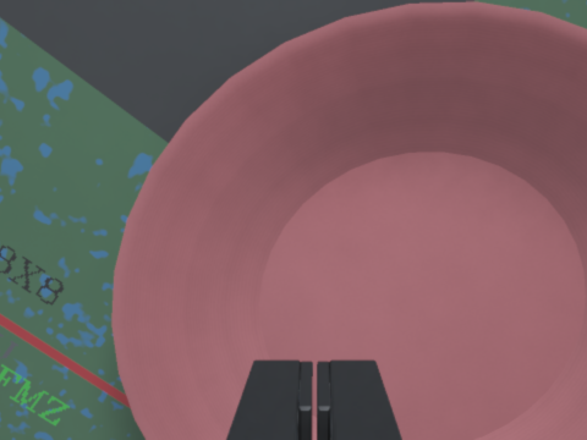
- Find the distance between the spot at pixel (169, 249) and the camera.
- 159 mm
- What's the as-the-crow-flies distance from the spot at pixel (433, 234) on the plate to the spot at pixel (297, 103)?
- 57 mm
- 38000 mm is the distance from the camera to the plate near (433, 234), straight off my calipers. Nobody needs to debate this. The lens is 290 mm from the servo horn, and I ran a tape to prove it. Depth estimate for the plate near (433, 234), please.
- Roughly 167 mm. The 38000 mm figure must have the wrong number or unit.
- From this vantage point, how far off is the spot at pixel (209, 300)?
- 170 mm
